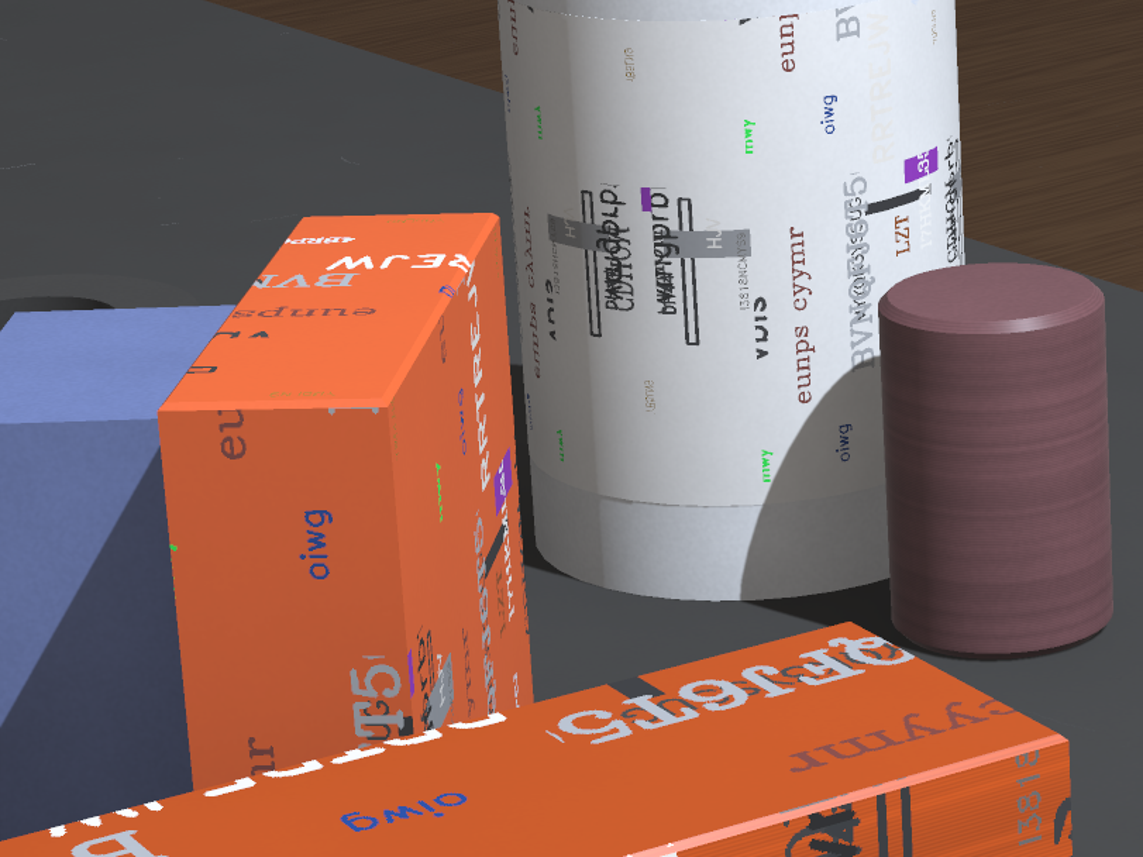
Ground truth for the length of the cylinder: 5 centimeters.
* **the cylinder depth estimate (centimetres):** 53
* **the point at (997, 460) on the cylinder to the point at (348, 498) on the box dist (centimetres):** 12
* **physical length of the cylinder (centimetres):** 5
